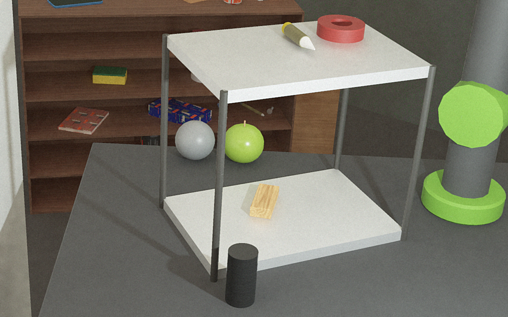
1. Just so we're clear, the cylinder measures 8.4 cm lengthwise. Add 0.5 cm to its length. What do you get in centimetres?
8.9 cm
